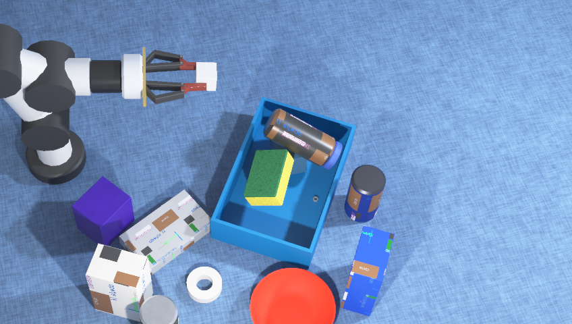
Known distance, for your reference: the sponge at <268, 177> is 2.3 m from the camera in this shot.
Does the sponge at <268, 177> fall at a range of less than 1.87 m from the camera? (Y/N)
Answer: N
